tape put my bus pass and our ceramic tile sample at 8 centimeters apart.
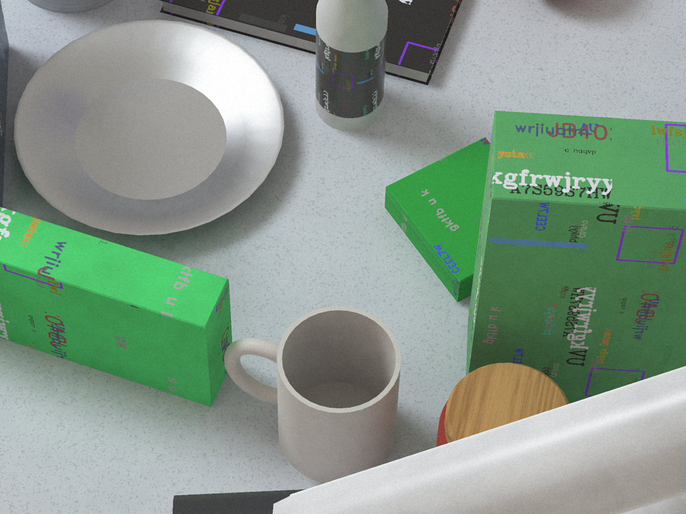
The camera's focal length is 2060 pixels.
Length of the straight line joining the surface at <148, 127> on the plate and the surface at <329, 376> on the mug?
Roughly 23 centimeters in a straight line.
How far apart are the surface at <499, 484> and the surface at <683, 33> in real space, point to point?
It comes to 81 centimeters.
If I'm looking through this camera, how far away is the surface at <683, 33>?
Around 146 centimeters.
